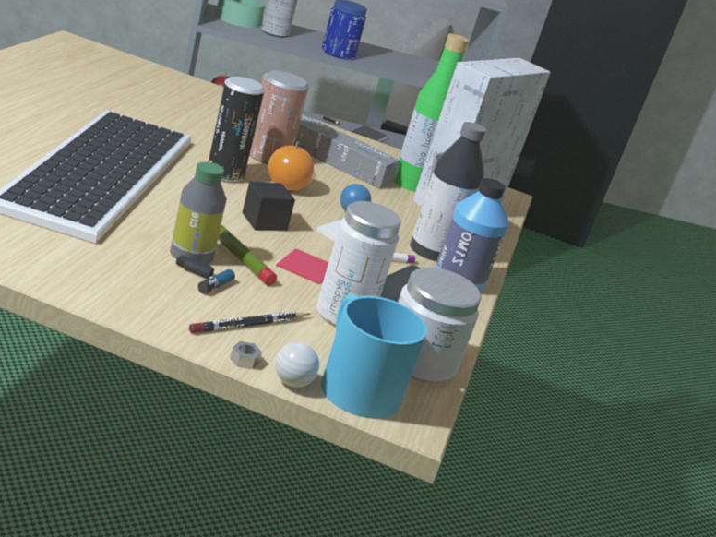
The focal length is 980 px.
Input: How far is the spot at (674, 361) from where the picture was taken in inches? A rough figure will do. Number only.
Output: 108
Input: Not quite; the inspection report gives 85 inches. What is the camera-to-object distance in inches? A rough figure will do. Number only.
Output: 85
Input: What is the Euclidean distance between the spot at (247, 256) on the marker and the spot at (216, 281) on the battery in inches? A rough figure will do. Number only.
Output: 2
